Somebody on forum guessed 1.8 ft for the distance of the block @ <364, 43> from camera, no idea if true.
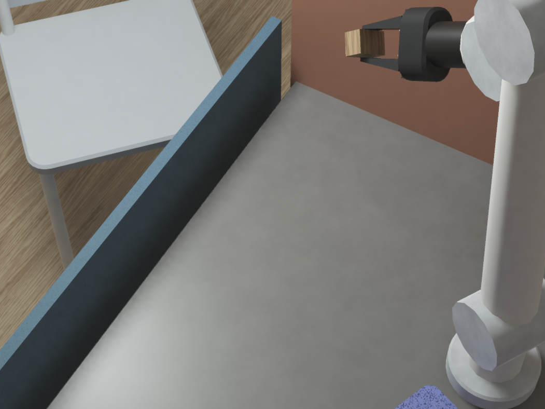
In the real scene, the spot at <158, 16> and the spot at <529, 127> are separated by 4.7 ft, point to point.
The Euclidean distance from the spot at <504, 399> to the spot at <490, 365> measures 0.4 ft.
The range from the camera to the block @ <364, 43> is 5.5 ft.
